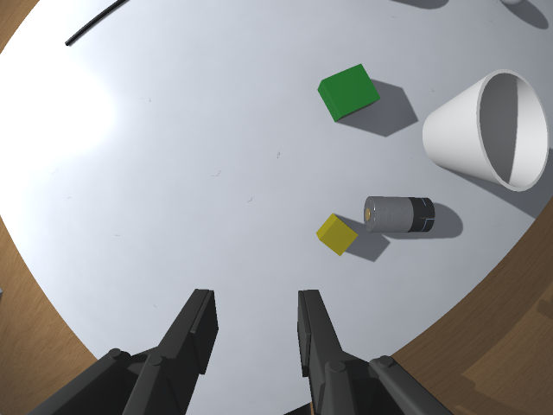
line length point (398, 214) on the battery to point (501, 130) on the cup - 13.6 centimetres
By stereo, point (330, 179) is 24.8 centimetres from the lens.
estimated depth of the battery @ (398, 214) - 21.8 centimetres
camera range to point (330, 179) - 24.8 centimetres
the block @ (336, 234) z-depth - 23 centimetres
